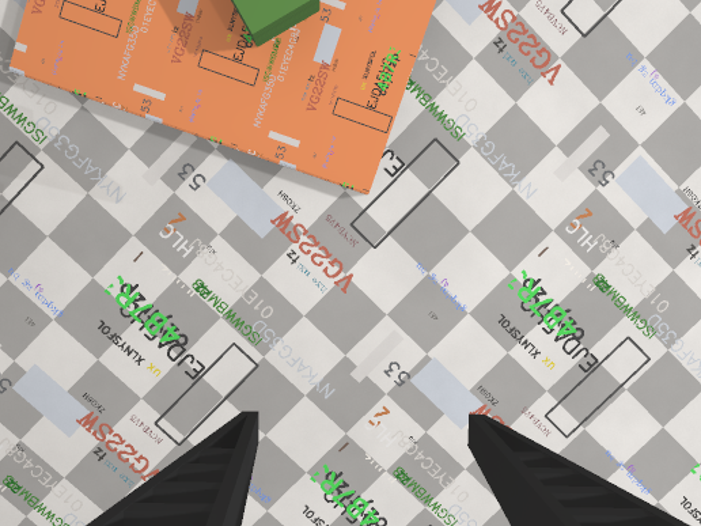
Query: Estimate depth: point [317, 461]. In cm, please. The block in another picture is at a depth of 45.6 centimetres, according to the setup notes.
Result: 35.5 centimetres
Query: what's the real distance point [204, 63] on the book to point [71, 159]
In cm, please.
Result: 9.6 centimetres
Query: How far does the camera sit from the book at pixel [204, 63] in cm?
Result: 30.6 centimetres
